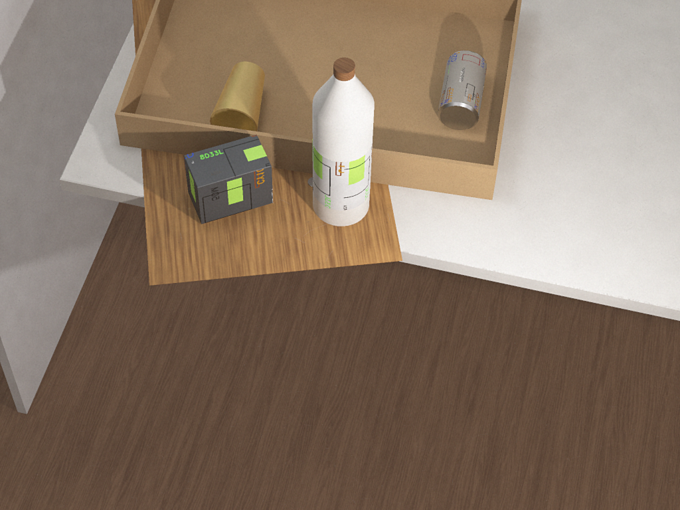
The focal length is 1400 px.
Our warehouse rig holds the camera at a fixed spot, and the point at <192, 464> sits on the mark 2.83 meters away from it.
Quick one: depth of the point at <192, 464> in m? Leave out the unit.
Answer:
2.83
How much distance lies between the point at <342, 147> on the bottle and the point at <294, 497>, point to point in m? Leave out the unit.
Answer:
1.02
